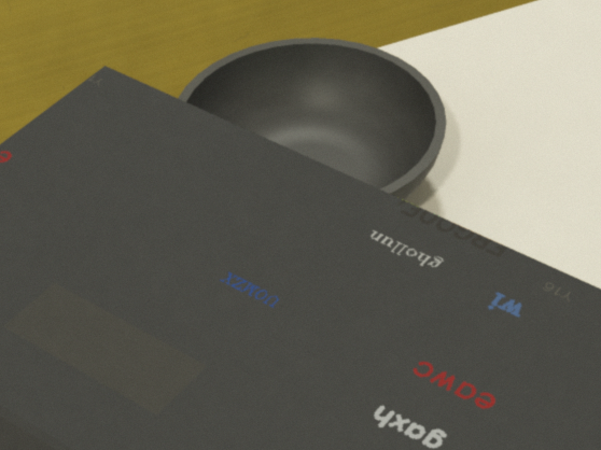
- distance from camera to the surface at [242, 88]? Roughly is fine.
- approximately 0.47 m
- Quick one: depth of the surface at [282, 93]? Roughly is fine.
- approximately 0.47 m
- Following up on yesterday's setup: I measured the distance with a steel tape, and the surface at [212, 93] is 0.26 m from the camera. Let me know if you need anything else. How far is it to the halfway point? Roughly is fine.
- 0.13 m
